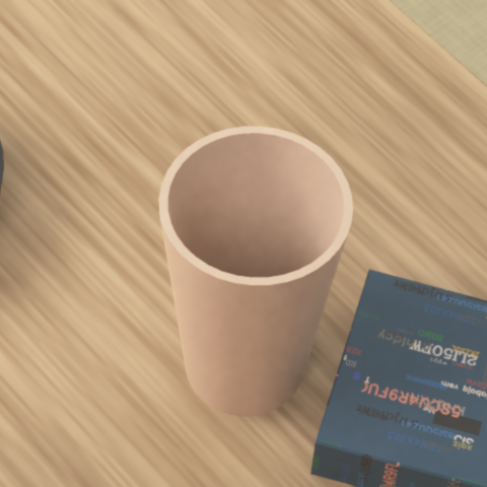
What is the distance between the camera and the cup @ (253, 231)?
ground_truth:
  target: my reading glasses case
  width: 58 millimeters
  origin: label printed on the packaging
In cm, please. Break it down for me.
True span: about 6.2 cm
Endpoints: (172, 283), (340, 255)
Apparent span = sqrt((340 - 172)^2 + (283 - 255)^2) = 170 px
Focal length: about 1850 px
Depth = focal length * true span / apparent span = 1850 * 6.2 / 170 = 67.5 cm
